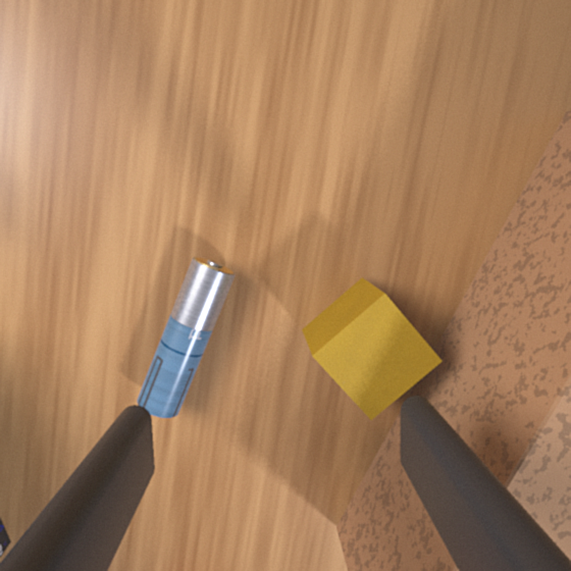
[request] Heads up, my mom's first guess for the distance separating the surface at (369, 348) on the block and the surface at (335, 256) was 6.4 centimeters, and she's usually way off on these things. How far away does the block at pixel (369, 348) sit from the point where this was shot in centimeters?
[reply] ~17.3 cm.
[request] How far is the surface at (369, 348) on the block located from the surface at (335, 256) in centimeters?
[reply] ~4.6 cm.
